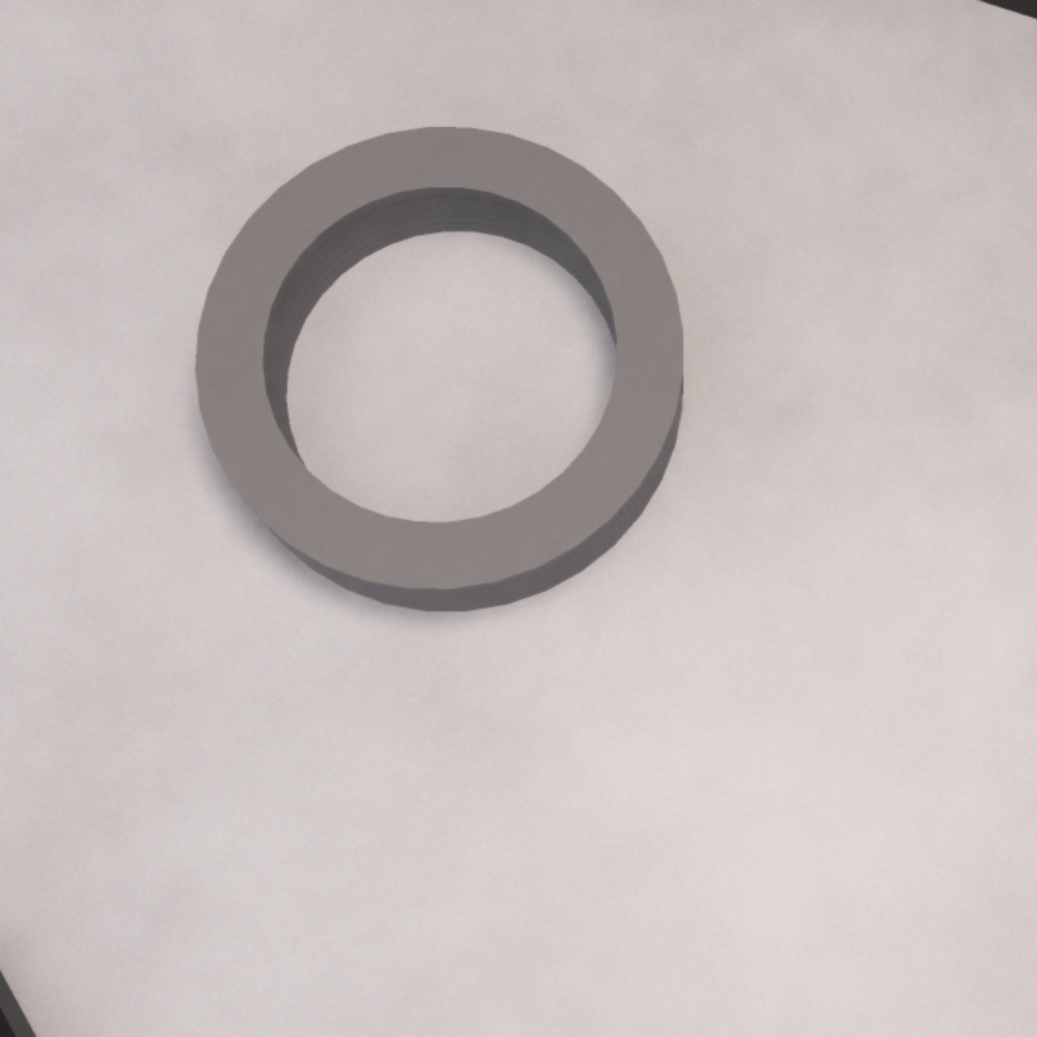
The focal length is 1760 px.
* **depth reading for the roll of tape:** 39 centimetres.
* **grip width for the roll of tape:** 10 centimetres.
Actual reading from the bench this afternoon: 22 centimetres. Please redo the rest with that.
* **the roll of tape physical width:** 22 centimetres.
